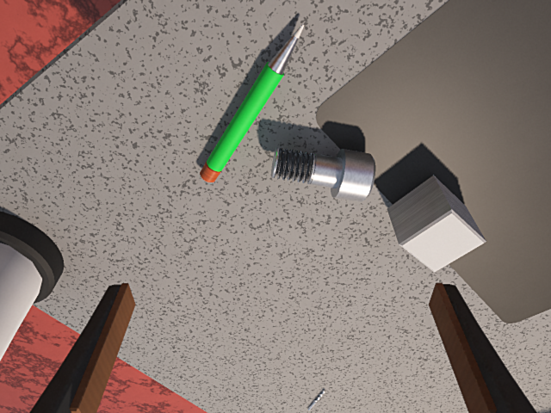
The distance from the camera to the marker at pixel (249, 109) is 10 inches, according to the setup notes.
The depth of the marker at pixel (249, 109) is 10 inches.
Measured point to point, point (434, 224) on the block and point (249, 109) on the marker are 5.7 inches apart.
